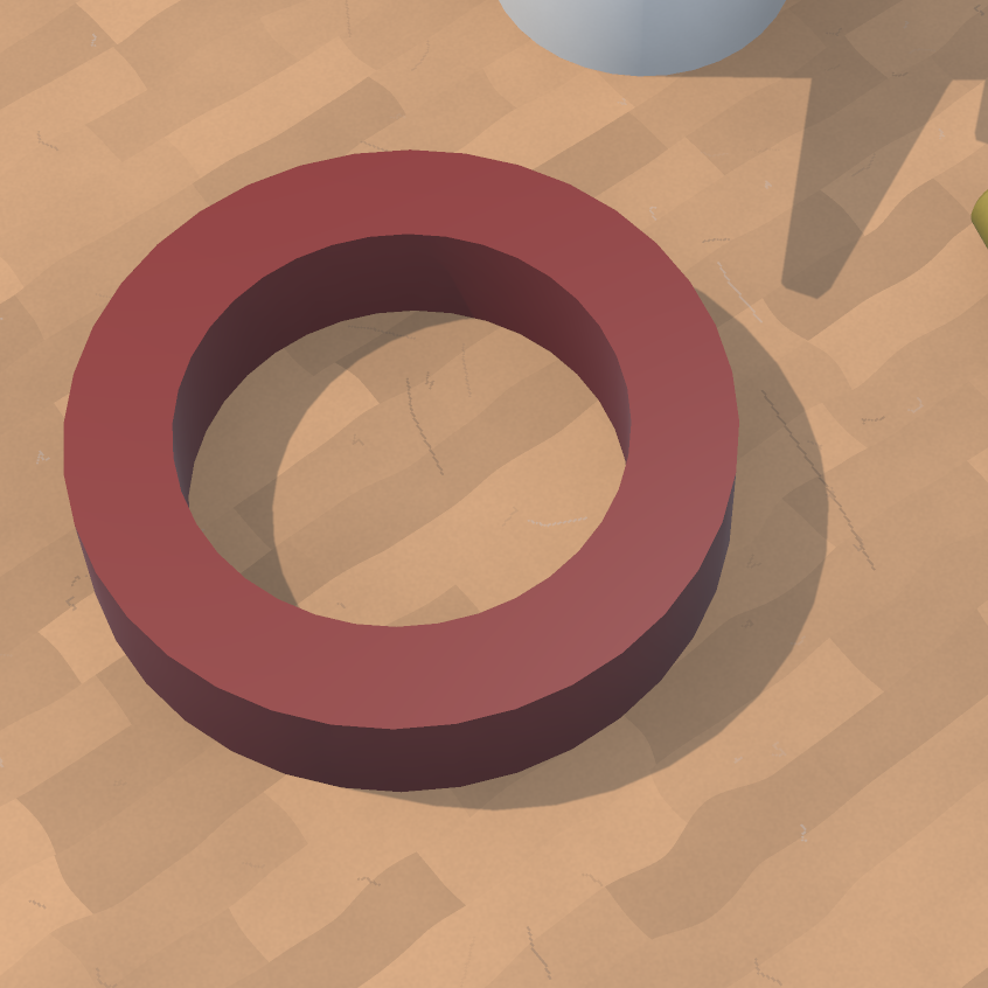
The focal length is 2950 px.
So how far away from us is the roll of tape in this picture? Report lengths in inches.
20.2
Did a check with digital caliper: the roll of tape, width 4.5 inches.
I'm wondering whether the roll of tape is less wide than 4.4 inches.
No
